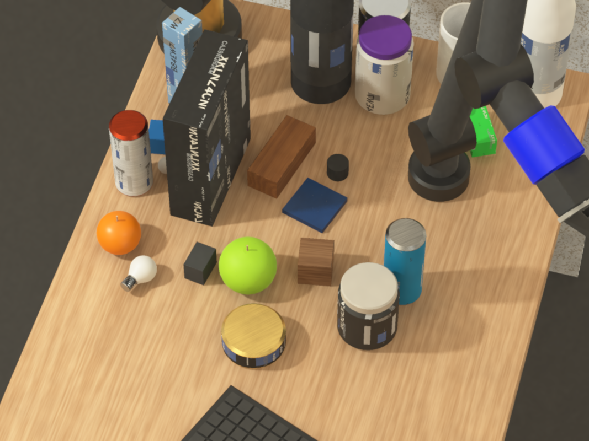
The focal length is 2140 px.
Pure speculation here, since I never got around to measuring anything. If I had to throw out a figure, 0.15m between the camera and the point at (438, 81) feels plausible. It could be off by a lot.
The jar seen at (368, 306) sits 2.75m from the camera.
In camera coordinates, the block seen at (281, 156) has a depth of 2.98m.
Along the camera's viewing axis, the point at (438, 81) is 3.1m out.
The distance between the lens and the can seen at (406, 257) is 2.78m.
